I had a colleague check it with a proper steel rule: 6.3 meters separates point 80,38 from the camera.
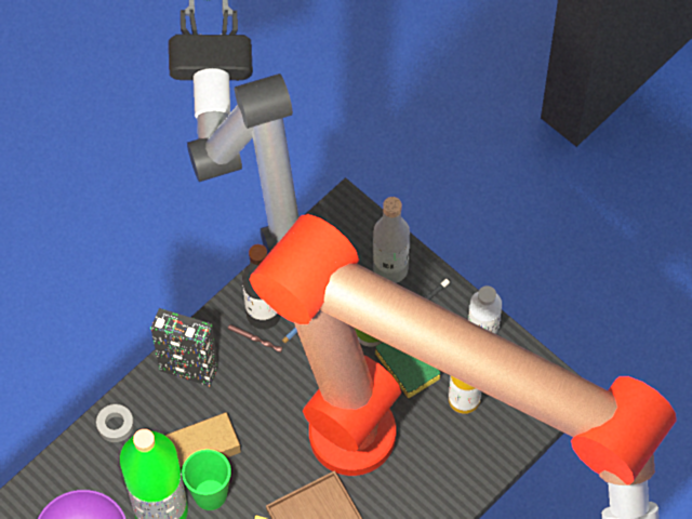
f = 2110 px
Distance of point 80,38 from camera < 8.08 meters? Yes
